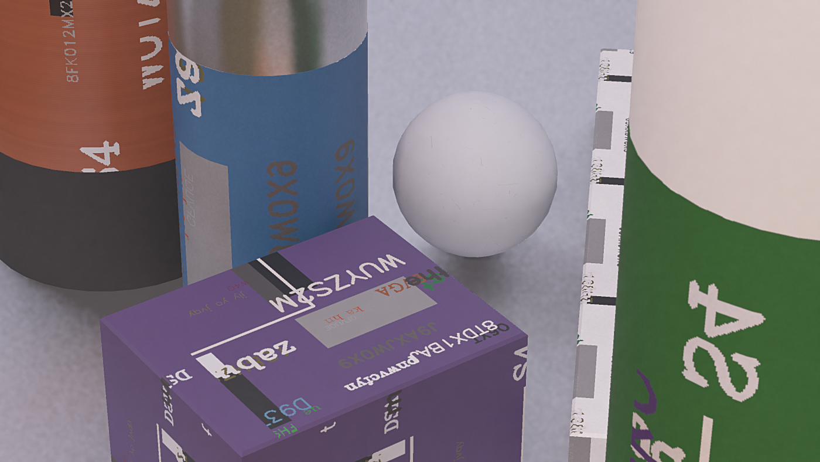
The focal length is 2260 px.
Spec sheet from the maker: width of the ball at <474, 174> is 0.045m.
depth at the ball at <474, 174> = 0.603m
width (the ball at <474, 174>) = 0.045m
